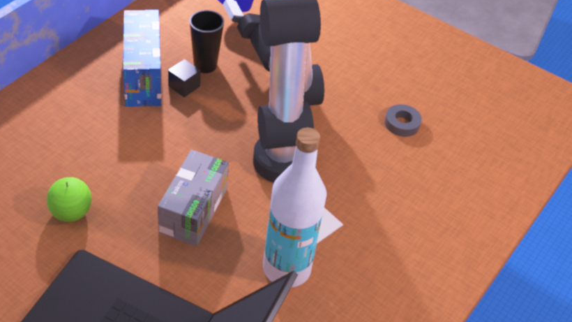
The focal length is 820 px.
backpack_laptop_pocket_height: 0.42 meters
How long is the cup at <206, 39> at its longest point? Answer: I'd put the cup at <206, 39> at 0.12 meters.
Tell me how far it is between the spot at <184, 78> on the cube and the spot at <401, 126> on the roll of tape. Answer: Close to 0.4 meters.
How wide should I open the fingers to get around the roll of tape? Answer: I'd put it at 0.06 meters.
